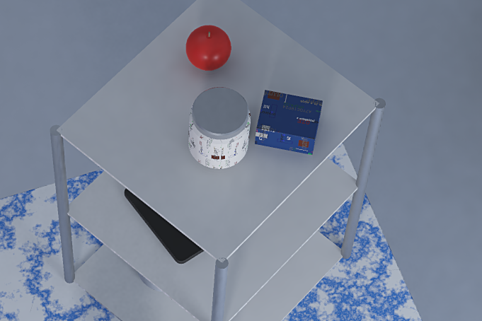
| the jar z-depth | 2.45 m |
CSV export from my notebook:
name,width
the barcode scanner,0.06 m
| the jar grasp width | 0.09 m |
